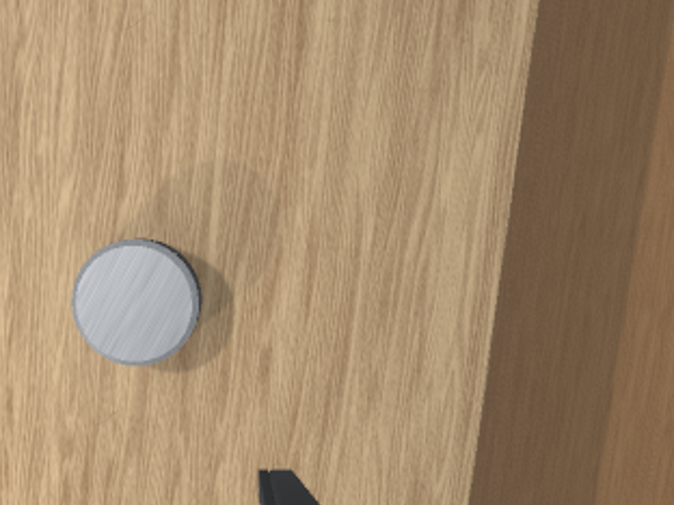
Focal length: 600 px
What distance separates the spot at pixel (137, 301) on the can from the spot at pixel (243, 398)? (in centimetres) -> about 10.8 centimeters
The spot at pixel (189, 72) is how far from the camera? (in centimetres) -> about 40.8 centimeters
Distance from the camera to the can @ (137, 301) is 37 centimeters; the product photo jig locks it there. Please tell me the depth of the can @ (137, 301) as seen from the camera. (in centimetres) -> 37 centimeters
